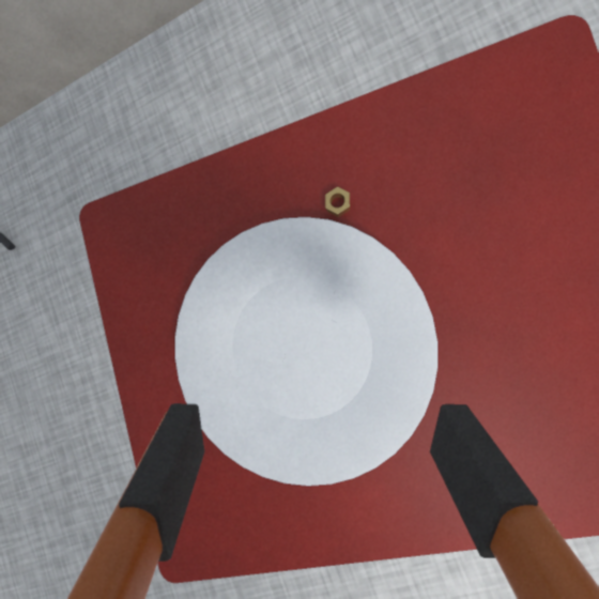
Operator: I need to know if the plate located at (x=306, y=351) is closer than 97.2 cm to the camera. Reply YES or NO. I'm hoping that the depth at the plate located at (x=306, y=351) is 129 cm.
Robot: YES
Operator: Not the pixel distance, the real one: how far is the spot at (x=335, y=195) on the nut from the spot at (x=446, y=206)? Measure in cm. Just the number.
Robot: 7.4
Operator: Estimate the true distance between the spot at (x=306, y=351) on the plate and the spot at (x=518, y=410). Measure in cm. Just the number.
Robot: 13.9
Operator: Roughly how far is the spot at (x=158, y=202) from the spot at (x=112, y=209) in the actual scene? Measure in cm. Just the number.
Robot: 4.2
